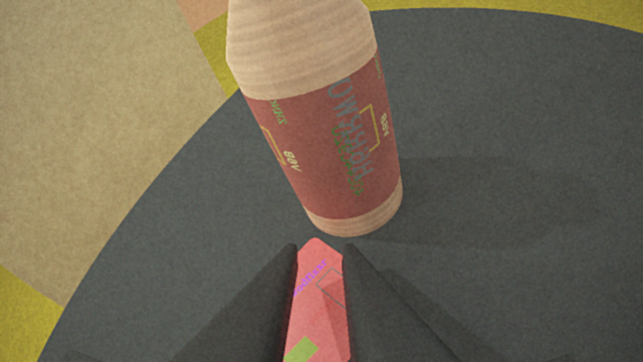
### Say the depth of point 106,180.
45.5 centimetres

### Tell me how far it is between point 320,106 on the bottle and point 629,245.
15.5 centimetres

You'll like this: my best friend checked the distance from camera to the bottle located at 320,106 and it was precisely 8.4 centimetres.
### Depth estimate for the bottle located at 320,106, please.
8.4 centimetres

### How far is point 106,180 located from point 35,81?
21.8 centimetres

